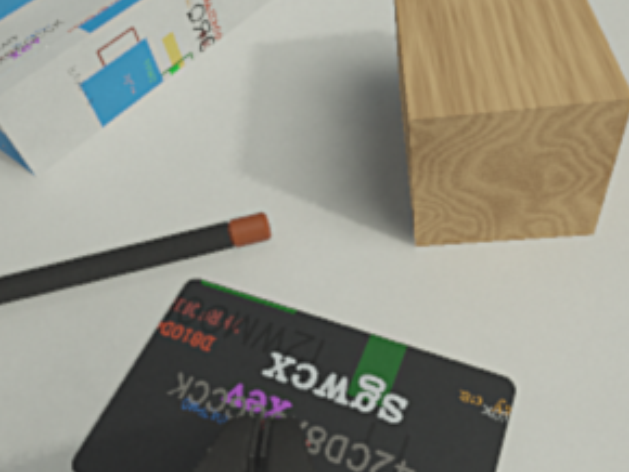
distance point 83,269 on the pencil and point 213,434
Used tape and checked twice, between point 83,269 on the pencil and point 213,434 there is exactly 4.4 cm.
4.4 cm
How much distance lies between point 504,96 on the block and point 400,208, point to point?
3.9 cm
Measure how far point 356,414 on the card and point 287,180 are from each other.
5.6 cm
